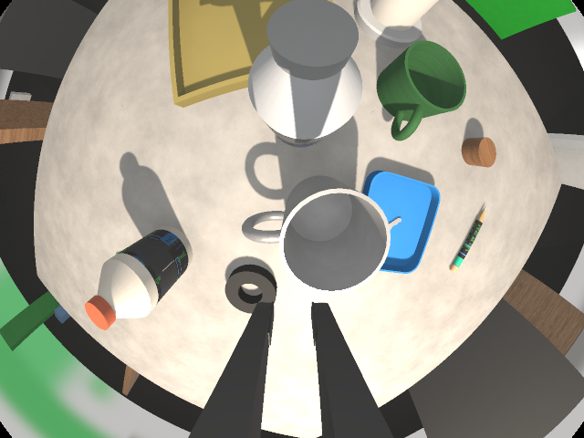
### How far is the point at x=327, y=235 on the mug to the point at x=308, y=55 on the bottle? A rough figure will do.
22 cm.

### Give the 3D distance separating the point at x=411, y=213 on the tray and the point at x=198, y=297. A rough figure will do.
32 cm.

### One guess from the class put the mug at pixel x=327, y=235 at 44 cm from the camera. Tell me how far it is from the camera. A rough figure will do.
26 cm.

